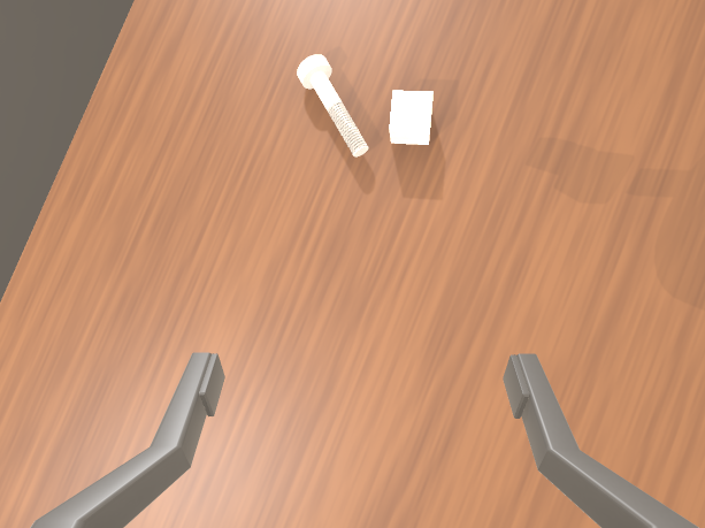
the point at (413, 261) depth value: 12 inches
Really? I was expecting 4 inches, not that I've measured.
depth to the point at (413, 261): 12 inches
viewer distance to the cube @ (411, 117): 11 inches
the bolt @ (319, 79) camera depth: 12 inches
